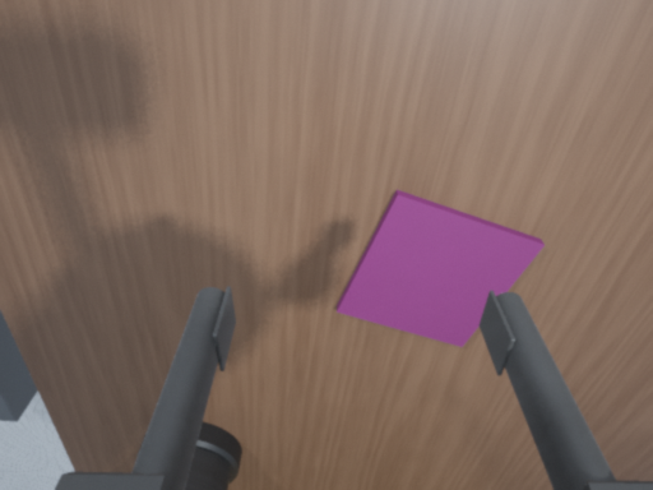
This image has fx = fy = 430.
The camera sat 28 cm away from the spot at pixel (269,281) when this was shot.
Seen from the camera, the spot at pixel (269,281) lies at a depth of 28 cm.
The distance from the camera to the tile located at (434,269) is 26.3 cm.
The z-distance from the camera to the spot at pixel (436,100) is 21.1 cm.
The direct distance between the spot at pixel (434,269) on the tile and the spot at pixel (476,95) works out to 10.3 cm.
